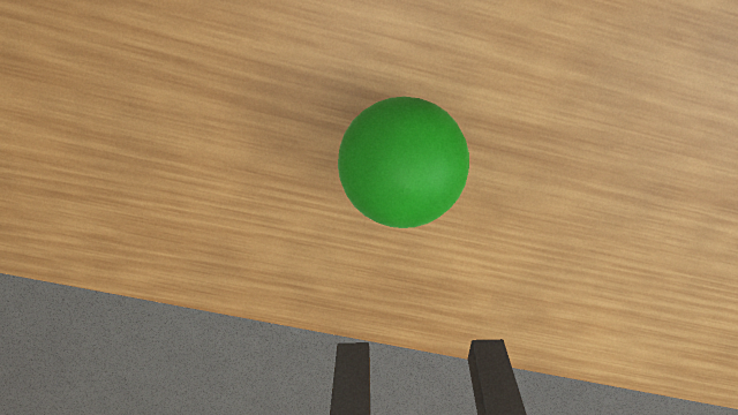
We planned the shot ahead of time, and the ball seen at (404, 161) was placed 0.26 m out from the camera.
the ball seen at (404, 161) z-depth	0.26 m
